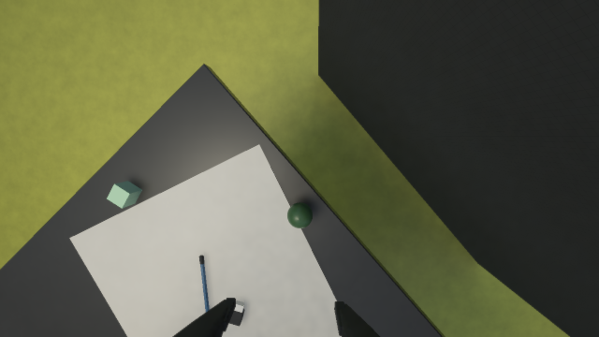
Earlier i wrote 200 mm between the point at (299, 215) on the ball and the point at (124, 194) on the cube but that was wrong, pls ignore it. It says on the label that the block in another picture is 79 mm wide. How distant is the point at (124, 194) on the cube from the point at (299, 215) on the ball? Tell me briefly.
Around 282 mm.
